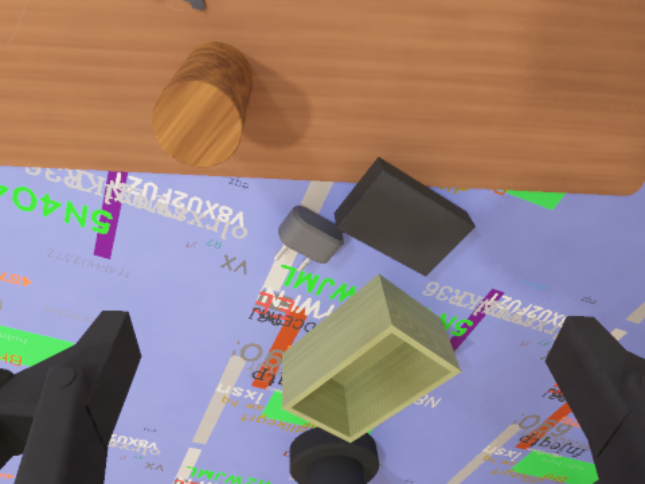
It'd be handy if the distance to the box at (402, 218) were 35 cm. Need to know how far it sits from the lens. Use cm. Around 29.2 cm.
